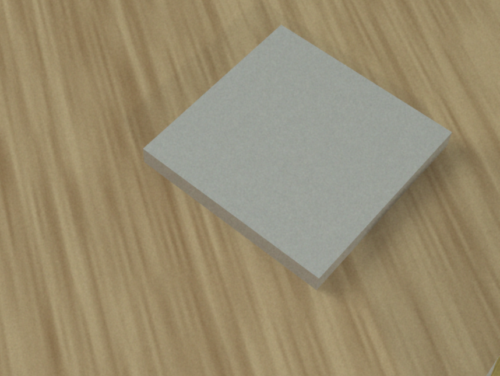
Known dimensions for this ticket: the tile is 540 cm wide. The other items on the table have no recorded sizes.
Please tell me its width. That 540 cm doesn't fit this picture. I'd estimate 8.1 cm.
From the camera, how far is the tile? Approx. 34.7 cm
